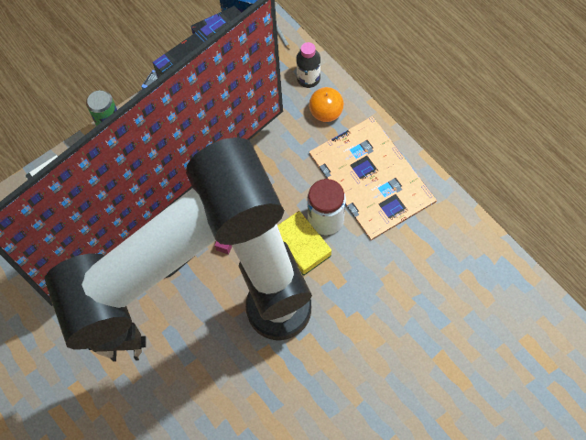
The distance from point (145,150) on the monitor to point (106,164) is 8.2 cm.
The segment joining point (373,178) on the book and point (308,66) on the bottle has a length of 27.3 cm.
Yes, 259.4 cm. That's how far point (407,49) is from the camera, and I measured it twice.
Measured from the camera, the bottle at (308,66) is 167.3 cm away.
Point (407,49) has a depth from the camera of 259.4 cm.
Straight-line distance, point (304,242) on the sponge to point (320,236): 3.3 cm.
